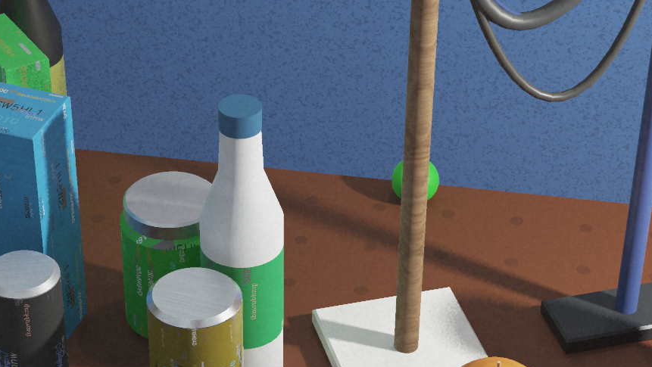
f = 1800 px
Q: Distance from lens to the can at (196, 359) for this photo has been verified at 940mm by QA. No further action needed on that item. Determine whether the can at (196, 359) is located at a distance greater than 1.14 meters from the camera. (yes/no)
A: No
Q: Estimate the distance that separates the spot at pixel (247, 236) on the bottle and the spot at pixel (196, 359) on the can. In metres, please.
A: About 0.07 meters
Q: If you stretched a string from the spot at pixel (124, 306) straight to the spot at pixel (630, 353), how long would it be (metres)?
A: About 0.3 meters
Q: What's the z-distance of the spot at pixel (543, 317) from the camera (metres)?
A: About 1.08 meters
